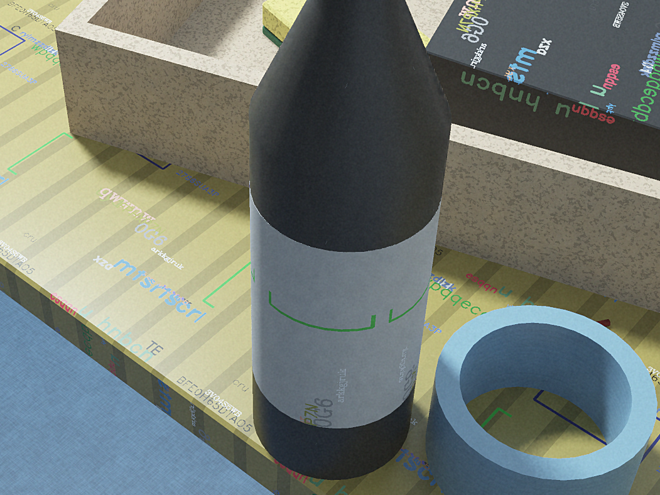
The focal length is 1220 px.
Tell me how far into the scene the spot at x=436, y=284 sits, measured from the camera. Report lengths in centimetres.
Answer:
around 65.3 centimeters
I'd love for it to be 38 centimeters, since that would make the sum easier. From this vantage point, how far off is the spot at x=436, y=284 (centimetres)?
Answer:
around 65.3 centimeters
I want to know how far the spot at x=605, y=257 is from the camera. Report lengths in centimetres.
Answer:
around 63.3 centimeters
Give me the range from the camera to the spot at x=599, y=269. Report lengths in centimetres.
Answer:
around 64 centimeters
